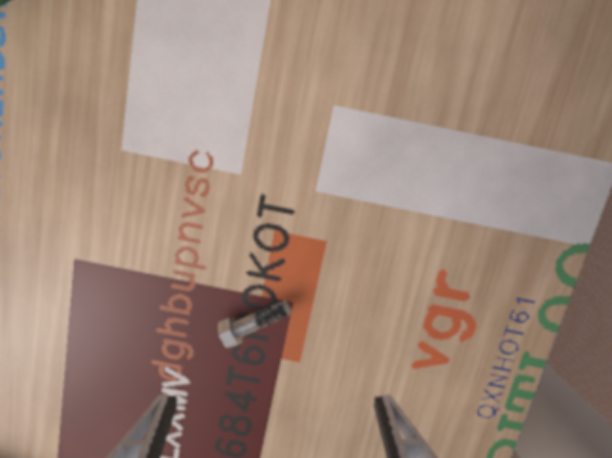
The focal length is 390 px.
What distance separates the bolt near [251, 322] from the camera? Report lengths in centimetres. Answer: 18.7 cm.
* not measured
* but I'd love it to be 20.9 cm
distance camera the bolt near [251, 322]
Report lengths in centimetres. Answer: 18.7 cm.
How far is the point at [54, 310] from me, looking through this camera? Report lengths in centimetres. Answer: 19.7 cm.
